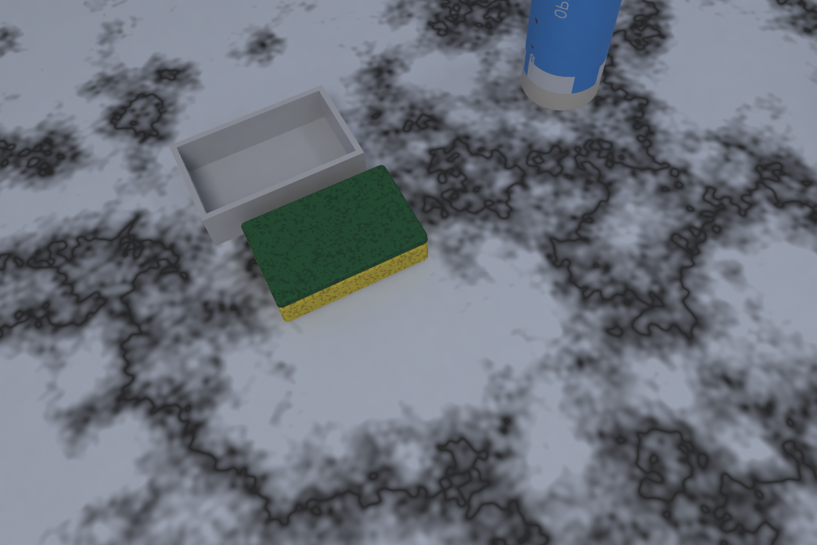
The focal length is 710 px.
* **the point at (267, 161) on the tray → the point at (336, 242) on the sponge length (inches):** 3.6
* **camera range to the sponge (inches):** 15.1
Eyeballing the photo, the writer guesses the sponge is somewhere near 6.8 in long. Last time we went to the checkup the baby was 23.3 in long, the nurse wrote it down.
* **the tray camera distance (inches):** 17.3
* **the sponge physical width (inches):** 2.4
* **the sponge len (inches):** 3.5
